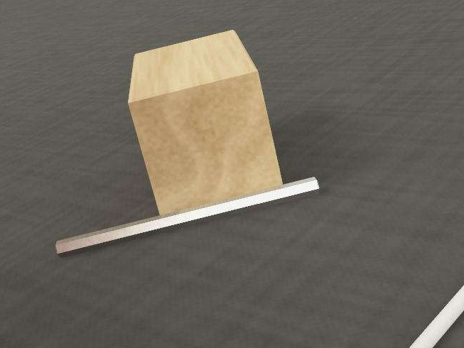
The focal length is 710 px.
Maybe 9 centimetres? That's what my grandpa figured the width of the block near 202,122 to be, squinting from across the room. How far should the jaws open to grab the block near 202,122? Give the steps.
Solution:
Distance ≈ 21.3 cm
Edges: (137, 137), (265, 105)
Span in the image = √((265 - 137)² + (137 - 105)²) = 132 px
Physical span = distance × span in the image / focal length = 21.3 × 132 / 710 = 4.0 cm
